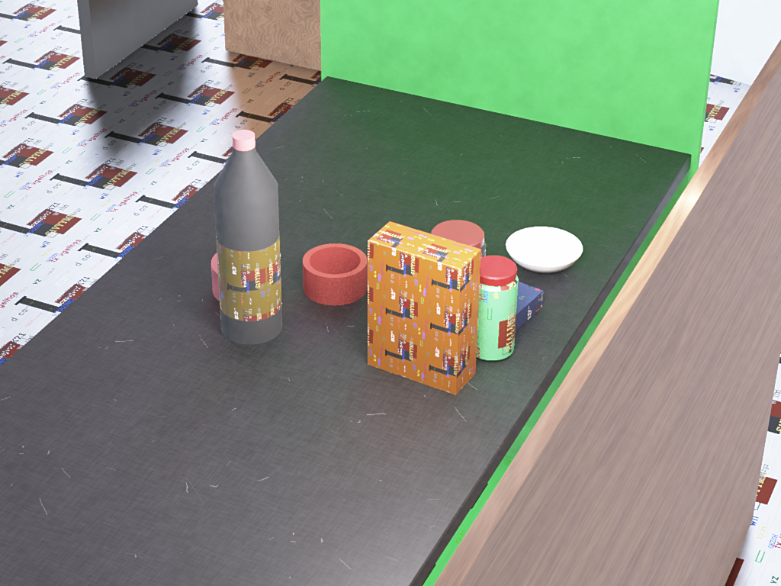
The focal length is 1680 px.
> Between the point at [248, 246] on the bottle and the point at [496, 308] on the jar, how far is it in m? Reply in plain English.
The distance is about 0.4 meters.
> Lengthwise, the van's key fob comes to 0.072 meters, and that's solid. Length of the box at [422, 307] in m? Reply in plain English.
It's about 0.2 meters long.
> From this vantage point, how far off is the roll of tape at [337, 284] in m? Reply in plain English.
Its depth is about 2.4 meters.
